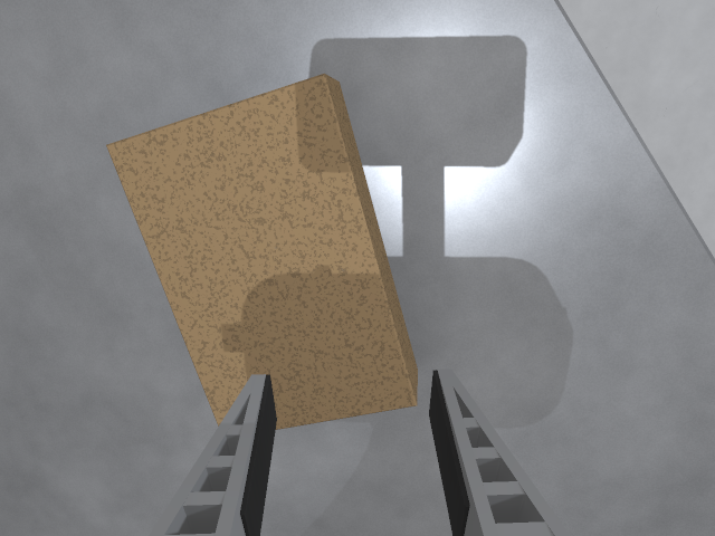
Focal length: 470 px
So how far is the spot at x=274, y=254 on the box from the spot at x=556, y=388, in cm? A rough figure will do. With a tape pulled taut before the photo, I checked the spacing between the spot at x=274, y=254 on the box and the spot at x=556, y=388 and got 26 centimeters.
I get 26 centimeters.
